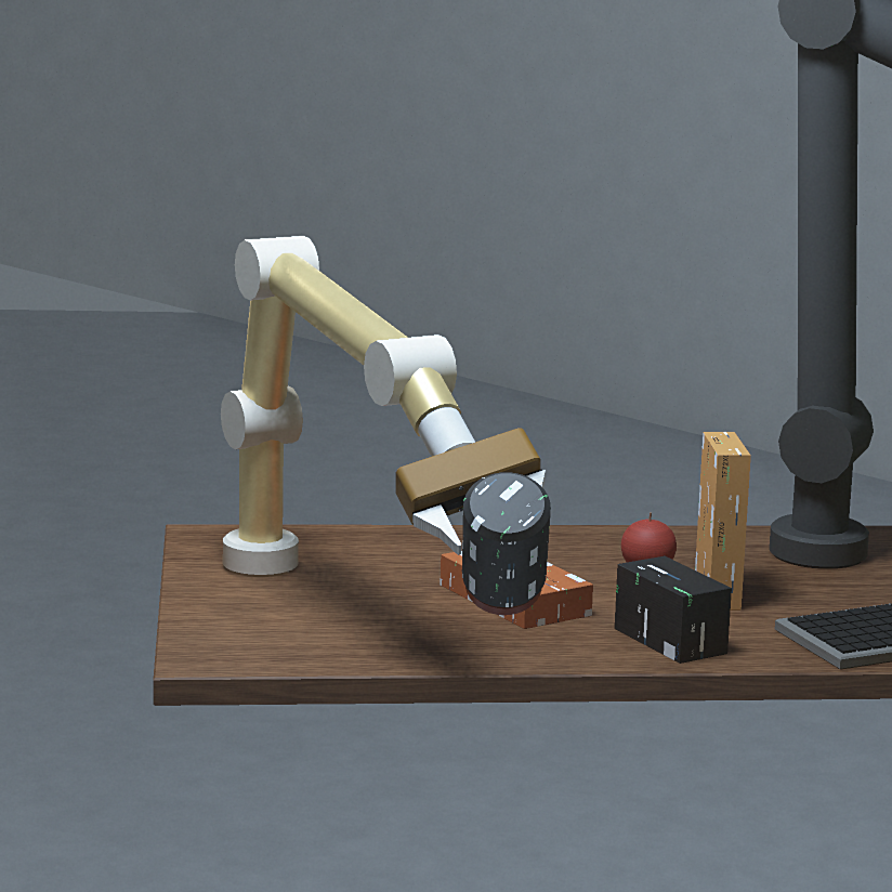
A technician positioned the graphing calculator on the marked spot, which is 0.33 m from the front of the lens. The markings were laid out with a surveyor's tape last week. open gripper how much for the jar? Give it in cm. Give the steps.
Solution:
Depth ~ 238.9 cm
Edge pixels: (462, 541), (547, 545)
Size in pixels = sqrt((547 - 462)**2 + (545 - 541)**2) = 85 px
Focal length ~ 2570 px
Real size = depth * size in pixels / focal length = 238.9 * 85 / 2570 = 7.9 cm
